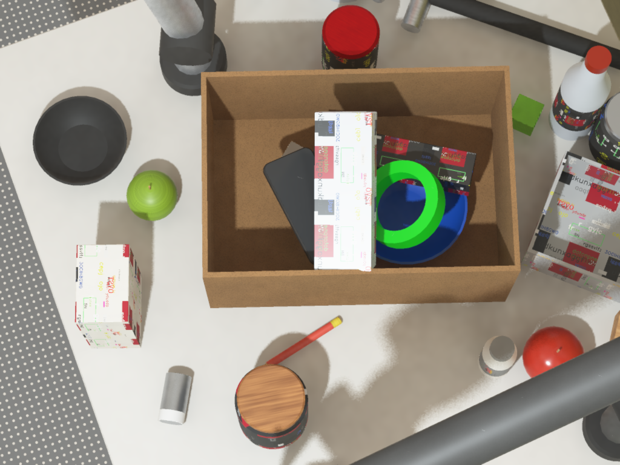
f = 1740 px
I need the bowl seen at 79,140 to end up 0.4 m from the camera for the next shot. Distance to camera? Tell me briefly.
About 2.29 m.
